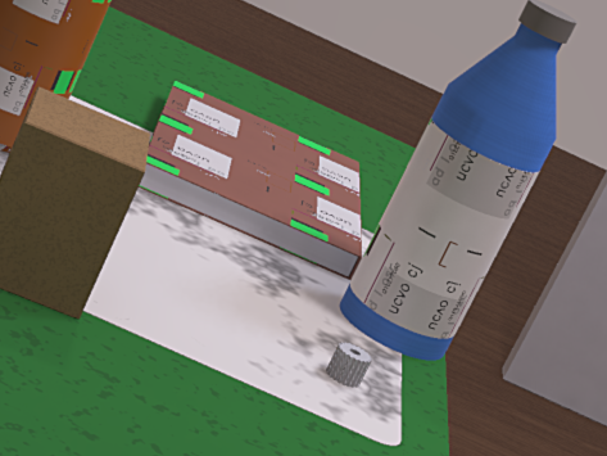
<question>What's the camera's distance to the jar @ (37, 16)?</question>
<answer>Roughly 99.9cm from the viewpoint.</answer>
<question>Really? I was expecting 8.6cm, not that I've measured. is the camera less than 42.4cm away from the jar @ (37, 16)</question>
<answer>No</answer>
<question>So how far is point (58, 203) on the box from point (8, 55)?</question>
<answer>Estimated: 19.5cm.</answer>
